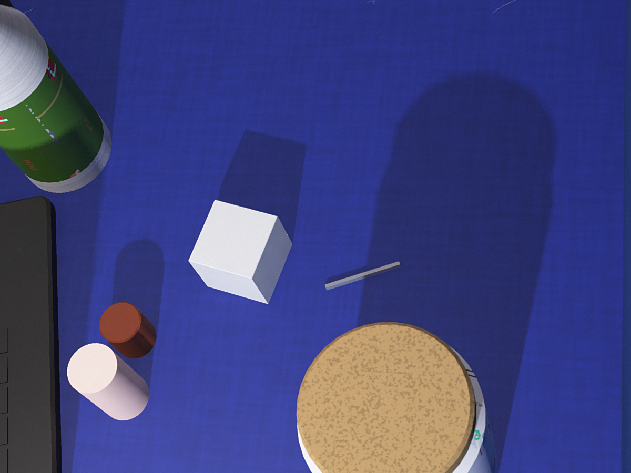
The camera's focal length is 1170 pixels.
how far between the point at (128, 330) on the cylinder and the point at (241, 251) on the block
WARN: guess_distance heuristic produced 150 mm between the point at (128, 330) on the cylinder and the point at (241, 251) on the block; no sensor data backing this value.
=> roughly 80 mm
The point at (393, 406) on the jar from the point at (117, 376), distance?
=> roughly 181 mm
